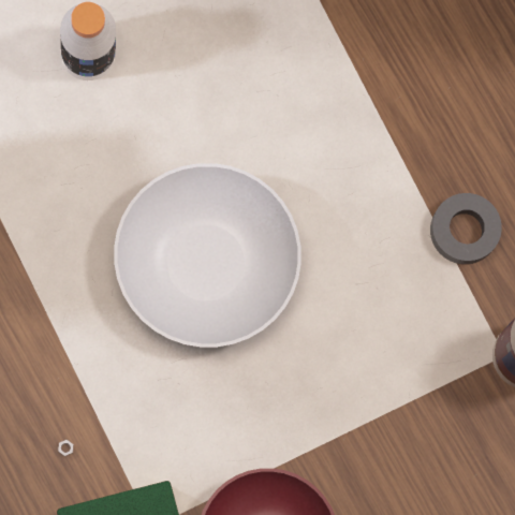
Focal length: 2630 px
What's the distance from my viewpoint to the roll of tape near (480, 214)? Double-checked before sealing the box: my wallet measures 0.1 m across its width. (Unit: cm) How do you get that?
True size ~ 6.6 cm
Edges: (440, 254), (490, 203)
Apparent size = sqrt((490 - 440)**2 + (254 - 203)**2) = 71 px
Distance from the camera = focal length * true size / apparent size = 2630 * 6.6 / 71 = 244.5 cm
